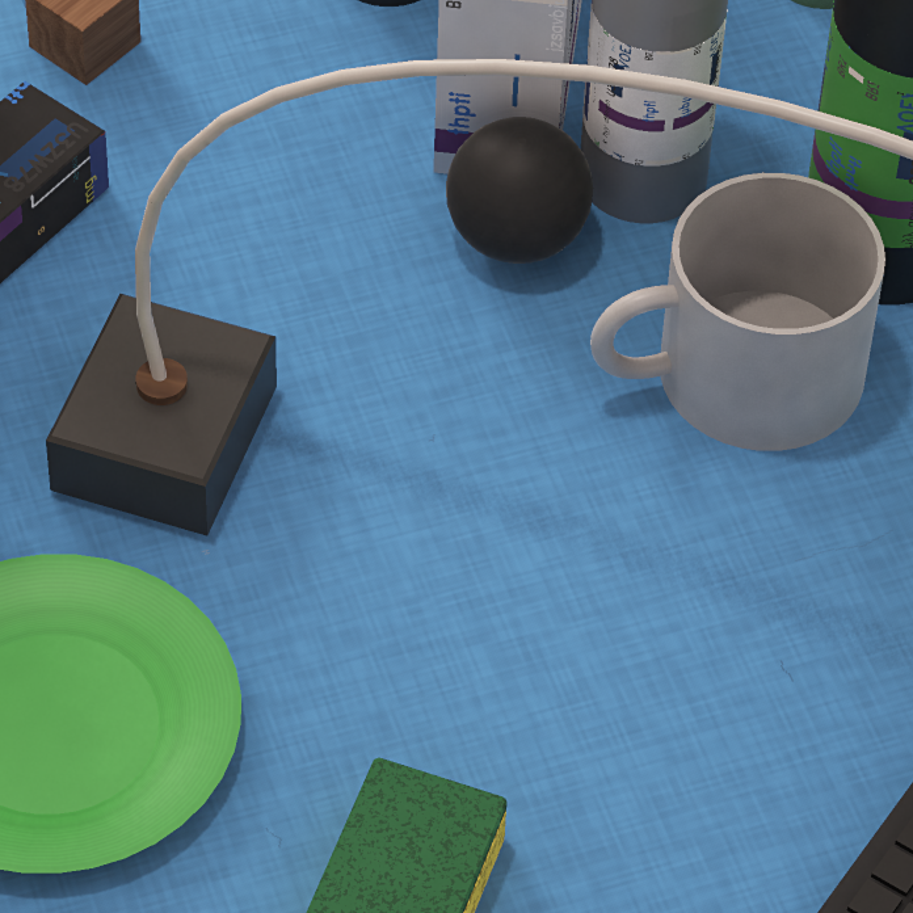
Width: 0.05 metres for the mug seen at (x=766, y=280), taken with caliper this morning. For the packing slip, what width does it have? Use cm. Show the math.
Physical size ≈ 5.0 cm (your figure)
Answer: 5.0 cm
